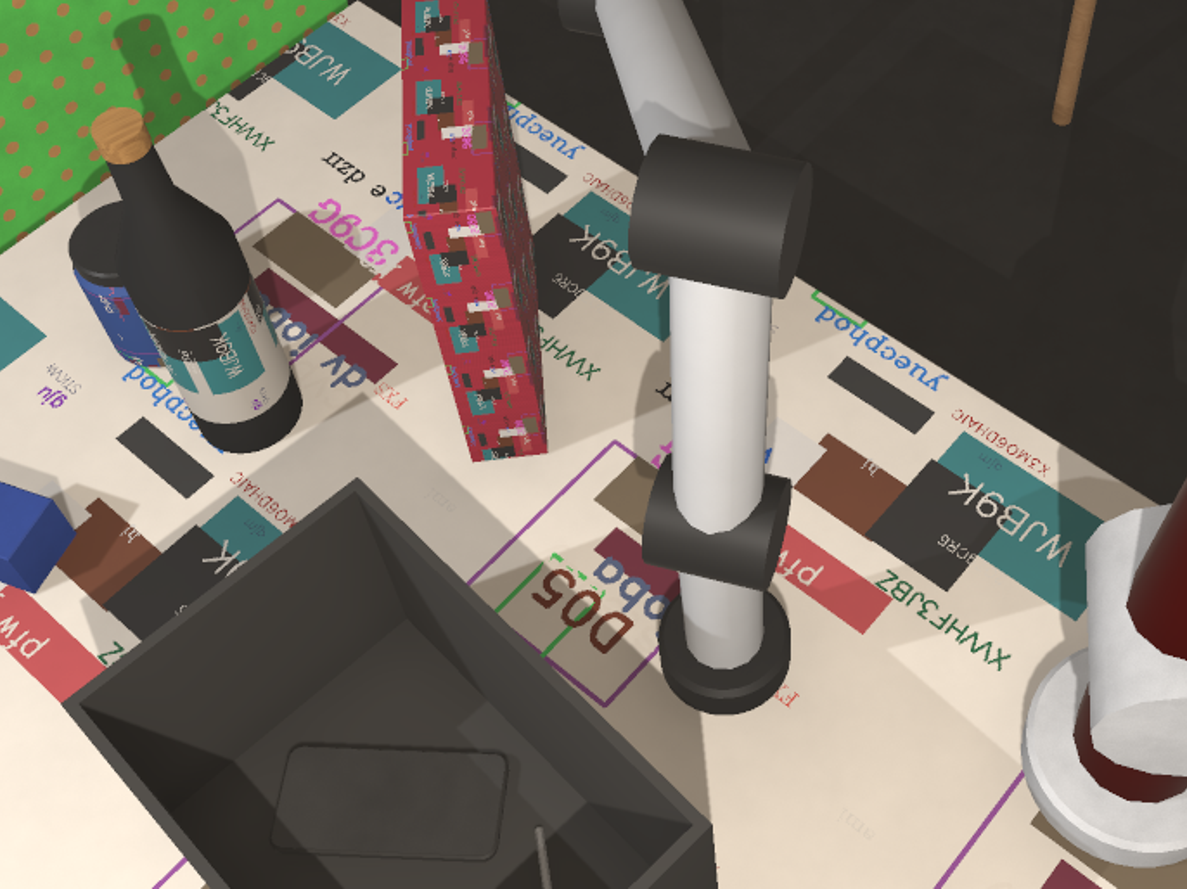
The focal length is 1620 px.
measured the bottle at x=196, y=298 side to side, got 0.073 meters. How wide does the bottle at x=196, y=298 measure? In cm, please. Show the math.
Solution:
True span = 7.3 cm (from the question)
No estimate is needed, so the answer is 7.3 cm.
